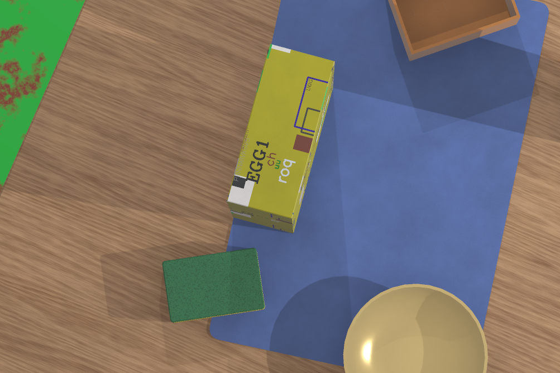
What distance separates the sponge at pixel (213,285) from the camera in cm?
Approximately 285 cm.

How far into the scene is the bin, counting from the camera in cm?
Approximately 290 cm.

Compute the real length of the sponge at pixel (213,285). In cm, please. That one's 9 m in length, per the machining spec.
About 9 cm, going by the photo. Is 9 m a typo?

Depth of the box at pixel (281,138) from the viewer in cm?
Approximately 266 cm.

